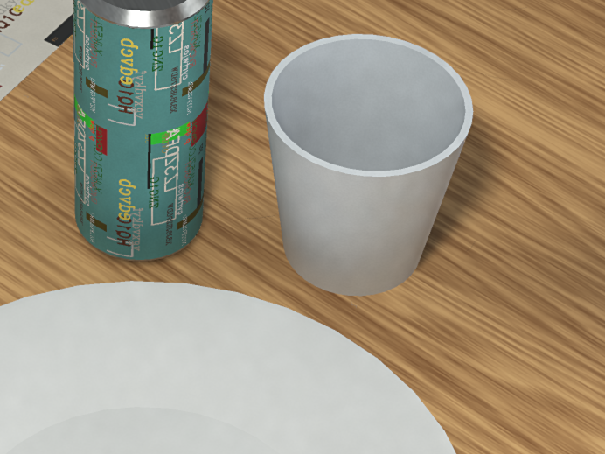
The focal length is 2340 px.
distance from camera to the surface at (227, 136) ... 101.5 cm
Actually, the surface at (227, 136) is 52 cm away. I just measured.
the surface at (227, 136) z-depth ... 52 cm
